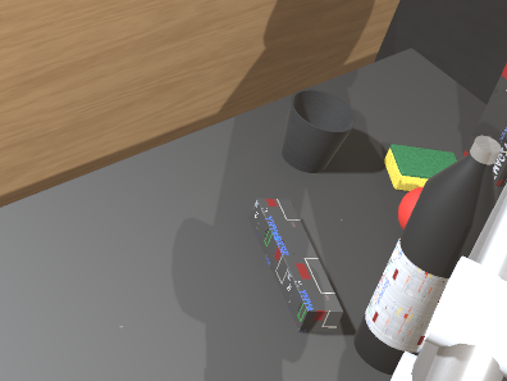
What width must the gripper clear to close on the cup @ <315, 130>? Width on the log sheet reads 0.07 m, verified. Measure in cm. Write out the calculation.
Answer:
Actual span = 7.0 cm (from the question)
No estimate is needed, so the answer is 7.0 cm.
